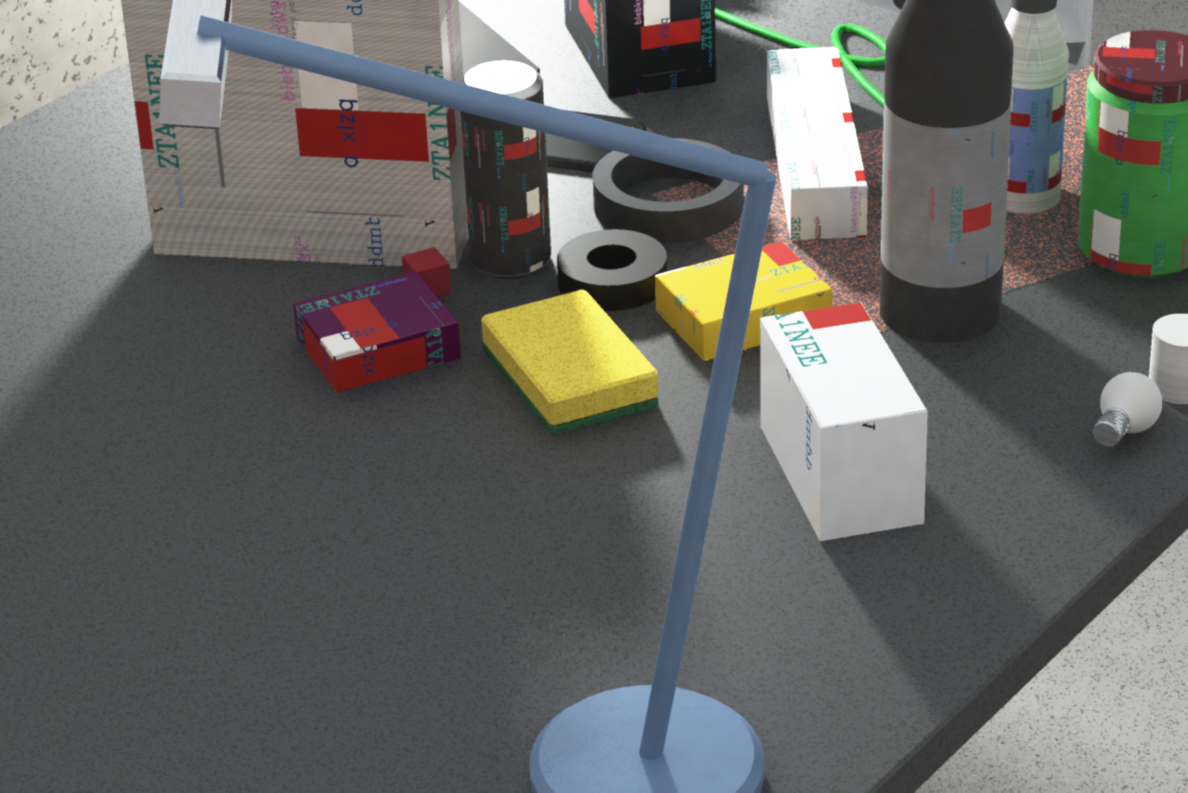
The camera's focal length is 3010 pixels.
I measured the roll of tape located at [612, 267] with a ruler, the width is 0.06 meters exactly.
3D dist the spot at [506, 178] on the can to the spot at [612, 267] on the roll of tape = 0.09 meters
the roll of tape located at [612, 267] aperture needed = 0.06 meters
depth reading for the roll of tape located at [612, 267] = 1.68 meters
